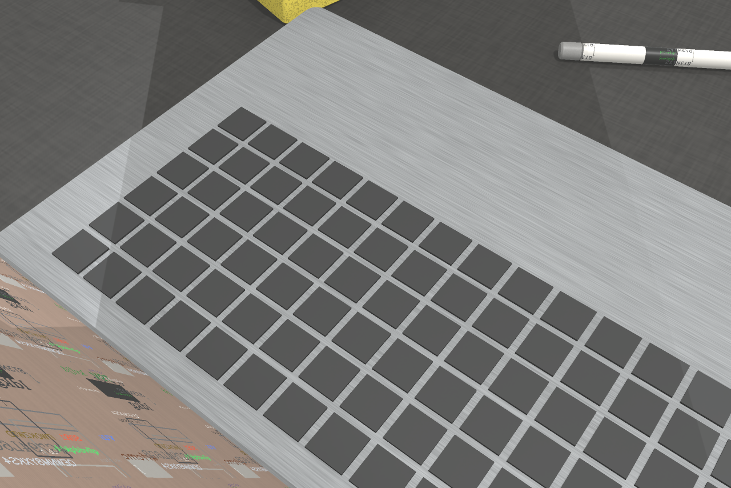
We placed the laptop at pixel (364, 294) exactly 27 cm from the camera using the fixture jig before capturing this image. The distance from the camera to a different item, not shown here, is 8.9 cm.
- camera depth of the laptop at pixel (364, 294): 27 cm.
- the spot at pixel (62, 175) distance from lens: 31.7 cm.
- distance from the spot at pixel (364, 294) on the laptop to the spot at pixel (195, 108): 12 cm.
